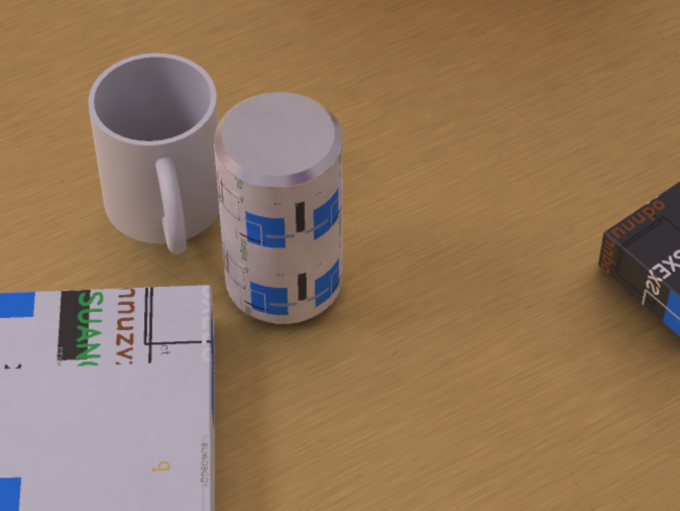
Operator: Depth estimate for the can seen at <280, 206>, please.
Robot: about 92 cm
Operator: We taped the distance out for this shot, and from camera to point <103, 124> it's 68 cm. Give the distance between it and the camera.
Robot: 68 cm
